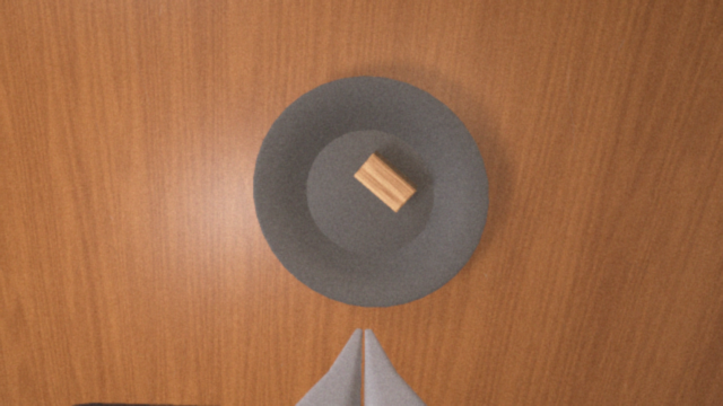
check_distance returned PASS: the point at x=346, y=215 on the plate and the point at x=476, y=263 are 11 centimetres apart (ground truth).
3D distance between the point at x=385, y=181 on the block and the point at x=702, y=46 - 22.1 centimetres
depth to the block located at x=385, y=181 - 30.3 centimetres
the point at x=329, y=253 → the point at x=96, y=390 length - 31.1 centimetres
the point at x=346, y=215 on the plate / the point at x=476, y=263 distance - 11 centimetres
